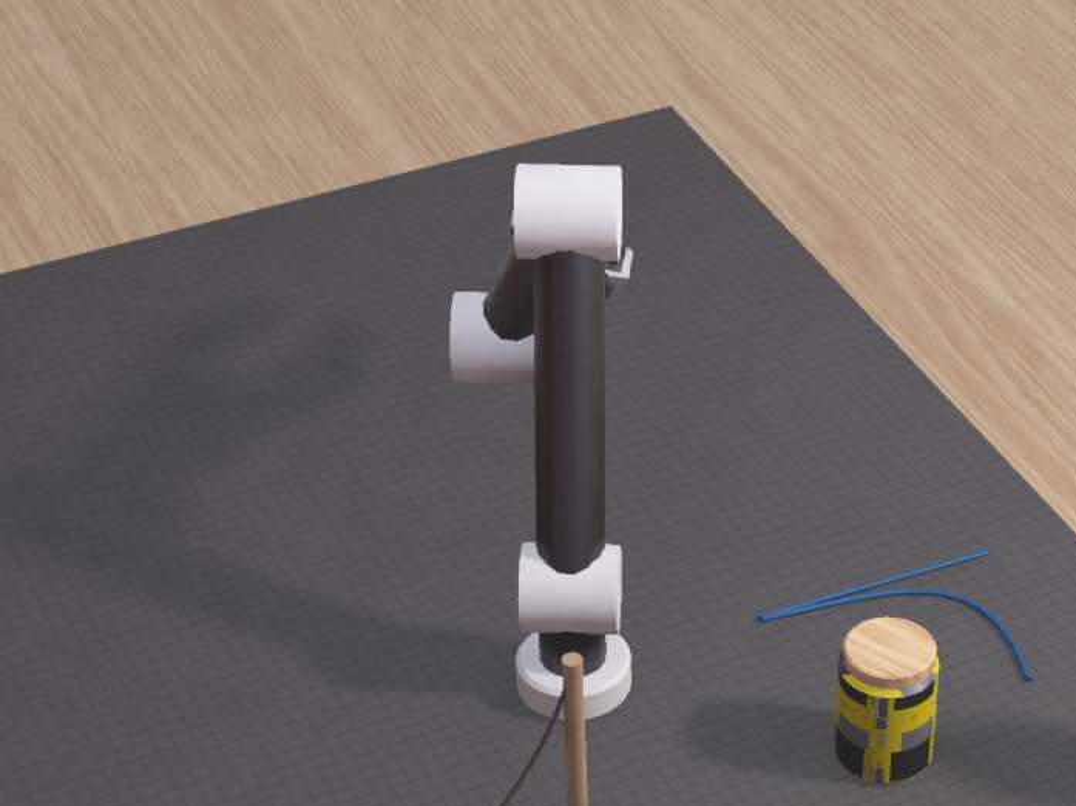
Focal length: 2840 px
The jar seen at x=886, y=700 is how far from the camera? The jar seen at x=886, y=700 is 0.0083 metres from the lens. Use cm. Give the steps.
0.0083 metres can't be right, so I'll go by the picture.
Physical span ≈ 14.0 cm
Edges: (883, 782), (890, 618)
Span in pixels = sqrt((890 - 883)^2 + (782 - 618)^2) = 164 px
Distance from the camera = focal length * physical span / span in pixels = 2840 * 14.0 / 164 = 242.4 cm
